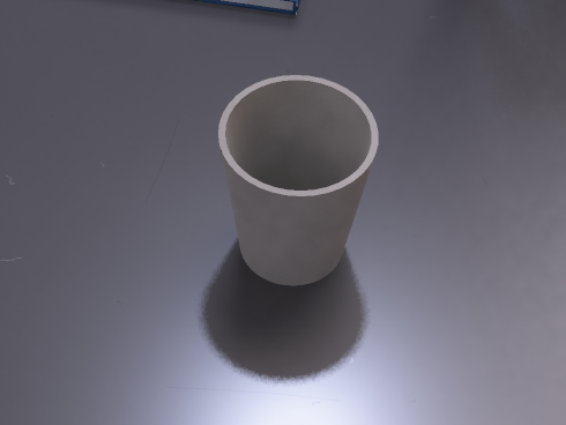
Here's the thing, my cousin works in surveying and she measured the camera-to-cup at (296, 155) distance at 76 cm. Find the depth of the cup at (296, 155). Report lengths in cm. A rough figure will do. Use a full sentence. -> Seen from the camera, the cup at (296, 155) lies at a depth of 76 cm.
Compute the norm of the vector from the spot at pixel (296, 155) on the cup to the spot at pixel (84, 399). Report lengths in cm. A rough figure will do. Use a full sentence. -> The 3D distance between the spot at pixel (296, 155) on the cup and the spot at pixel (84, 399) comes to 15 cm.
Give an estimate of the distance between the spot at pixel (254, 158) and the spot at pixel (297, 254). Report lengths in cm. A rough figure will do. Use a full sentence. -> The straight-line distance between the spot at pixel (254, 158) and the spot at pixel (297, 254) is 5 cm.
